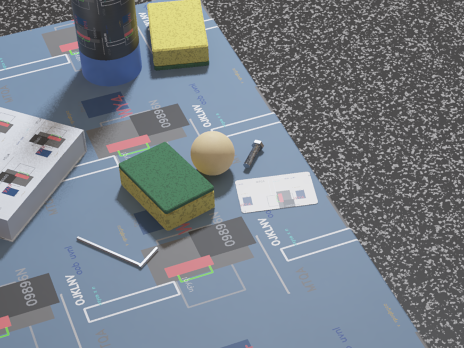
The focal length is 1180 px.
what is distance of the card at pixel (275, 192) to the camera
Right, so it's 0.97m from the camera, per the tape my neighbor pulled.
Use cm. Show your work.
Distance from the camera = 97.0 cm (given)
Answer: 97.0 cm
